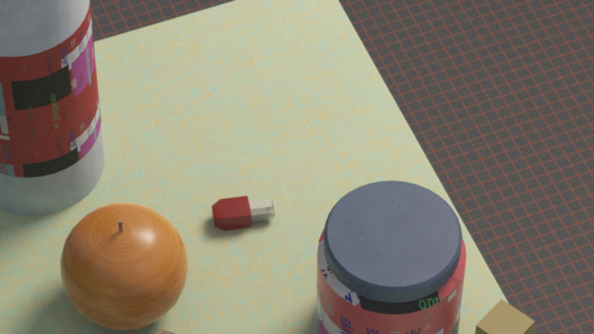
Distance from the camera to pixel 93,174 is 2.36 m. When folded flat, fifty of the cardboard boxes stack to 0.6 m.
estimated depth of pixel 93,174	2.36 m
